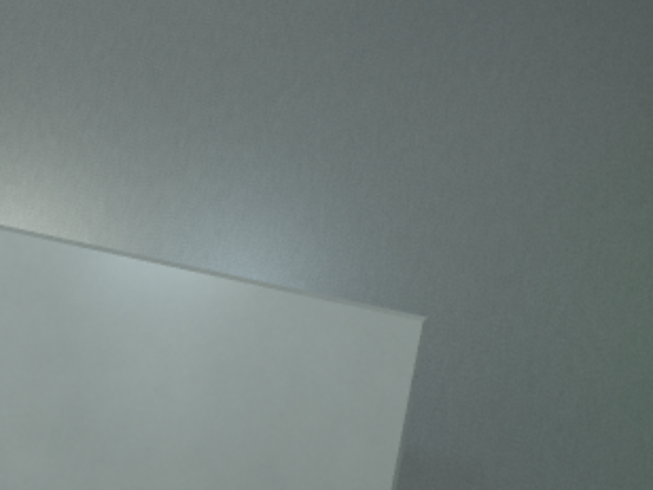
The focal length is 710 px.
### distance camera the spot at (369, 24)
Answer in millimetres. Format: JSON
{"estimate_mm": 1031}

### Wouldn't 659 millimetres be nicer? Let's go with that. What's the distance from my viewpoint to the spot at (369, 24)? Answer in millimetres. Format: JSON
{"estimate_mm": 1031}

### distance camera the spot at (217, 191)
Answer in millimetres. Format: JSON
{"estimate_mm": 978}

